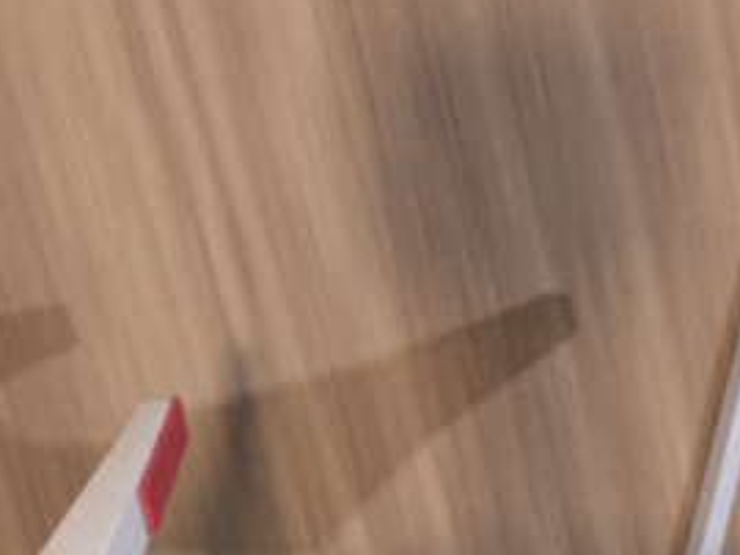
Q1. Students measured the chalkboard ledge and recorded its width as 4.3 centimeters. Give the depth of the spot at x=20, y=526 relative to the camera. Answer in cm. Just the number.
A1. 16.1

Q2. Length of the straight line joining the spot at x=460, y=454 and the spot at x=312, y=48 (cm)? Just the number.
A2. 6.6

